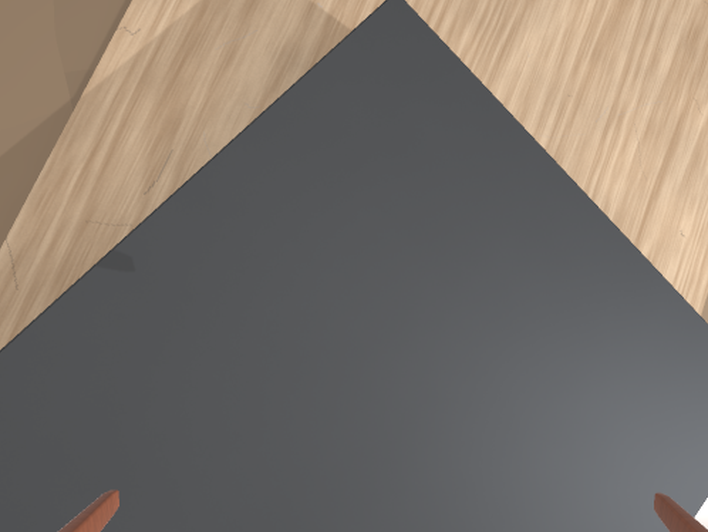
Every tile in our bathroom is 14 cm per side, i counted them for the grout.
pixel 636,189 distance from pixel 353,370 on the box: 17 cm.
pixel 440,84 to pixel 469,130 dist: 2 cm.
